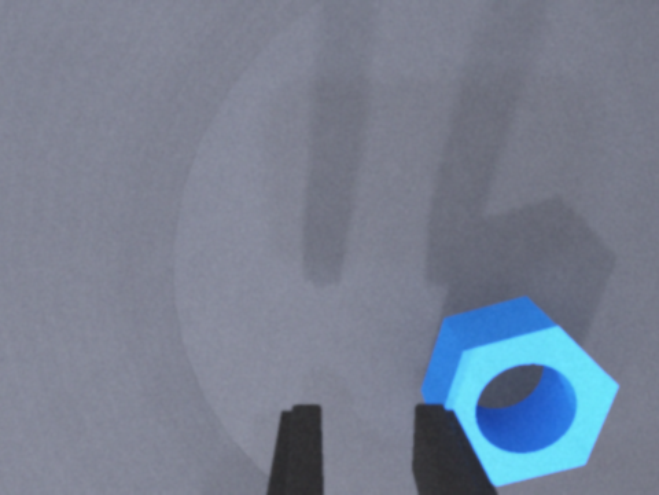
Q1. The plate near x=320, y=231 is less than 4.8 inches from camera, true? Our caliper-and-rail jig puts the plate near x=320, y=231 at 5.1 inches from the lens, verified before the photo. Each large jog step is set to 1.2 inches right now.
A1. no

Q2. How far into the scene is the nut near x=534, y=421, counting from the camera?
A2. about 5.3 inches

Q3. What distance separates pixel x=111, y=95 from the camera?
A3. about 4.5 inches

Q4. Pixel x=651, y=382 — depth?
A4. about 5.6 inches

